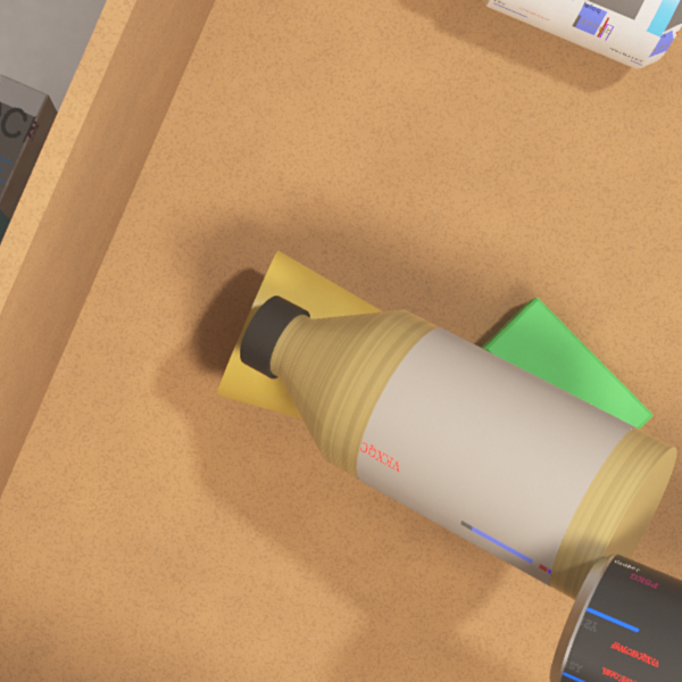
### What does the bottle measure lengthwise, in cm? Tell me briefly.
Estimated 16.6 cm.

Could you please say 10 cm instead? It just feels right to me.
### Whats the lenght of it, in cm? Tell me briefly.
16.6 cm or so.

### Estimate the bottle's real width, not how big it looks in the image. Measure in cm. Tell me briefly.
I'd estimate 6.4 cm.

